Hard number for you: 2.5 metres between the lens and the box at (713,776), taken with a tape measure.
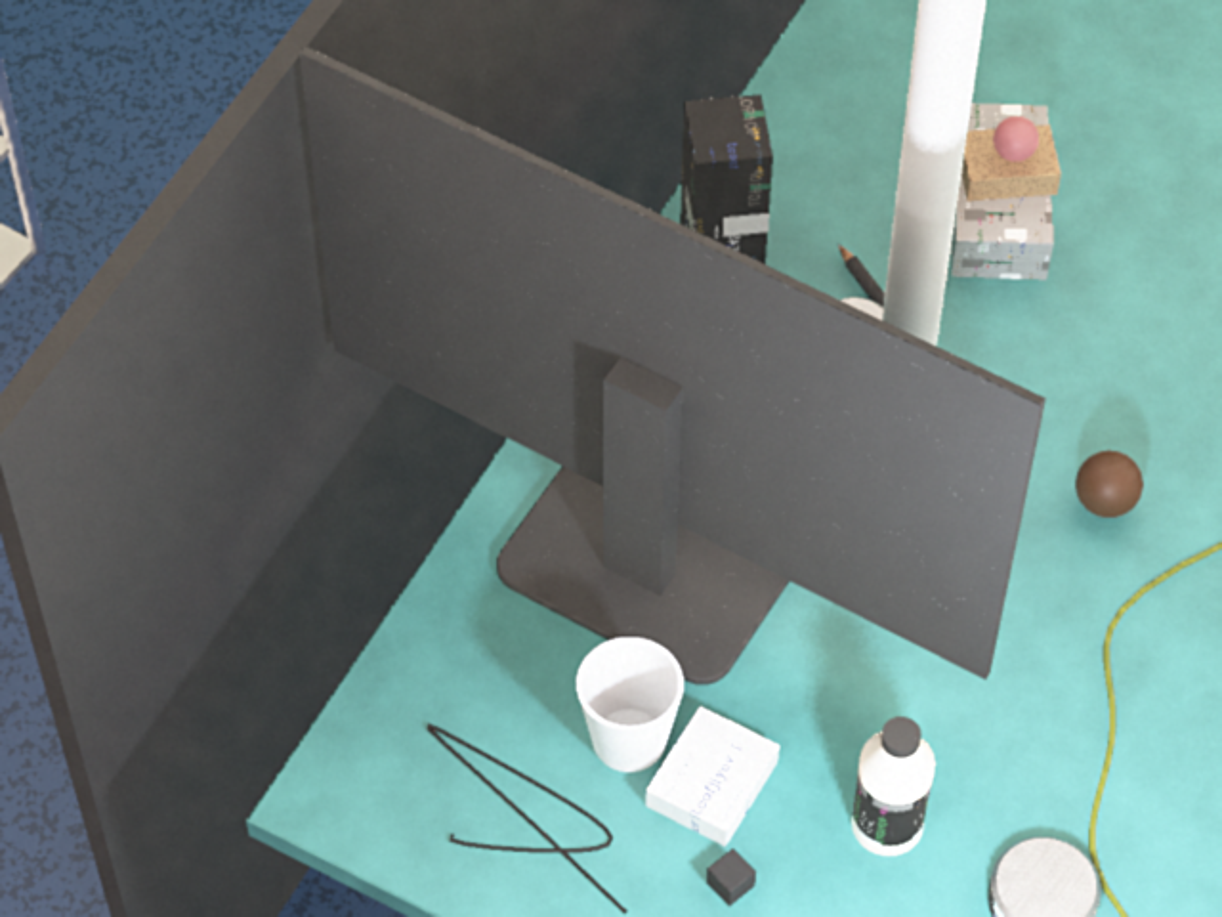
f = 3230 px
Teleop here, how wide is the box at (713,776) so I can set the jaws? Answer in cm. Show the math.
Depth: about 250.0 cm (as stated)
Edges: (673, 751), (751, 799)
Size in the image = sqrt((751 - 673)^2 + (799 - 751)^2) = 92 px
Physical size = depth * size in the image / focal length = 250.0 * 92 / 3230 = 7.1 cm
